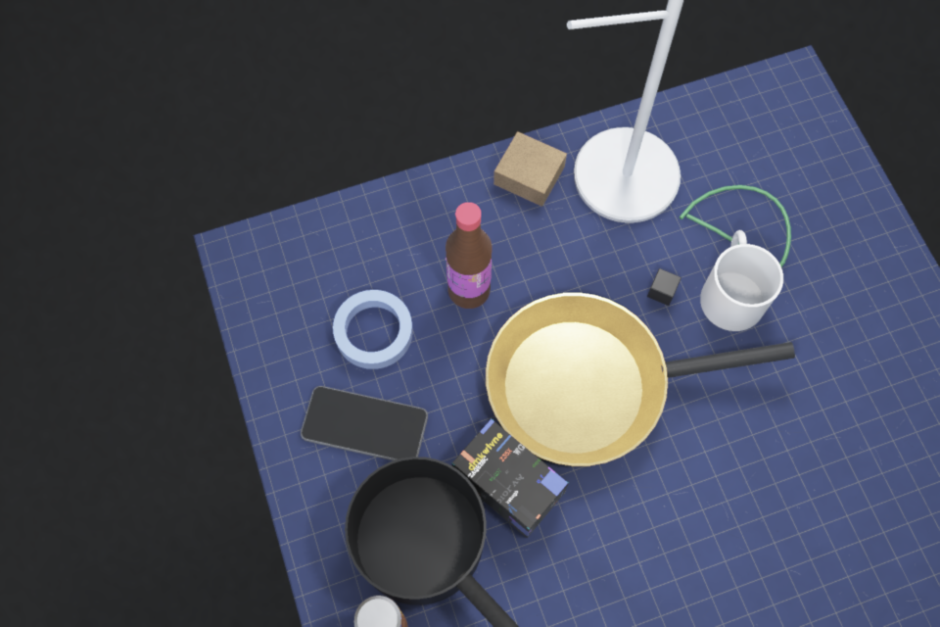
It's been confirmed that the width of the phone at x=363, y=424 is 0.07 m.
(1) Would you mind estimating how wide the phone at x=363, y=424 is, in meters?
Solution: It's 0.07 m, as stated.
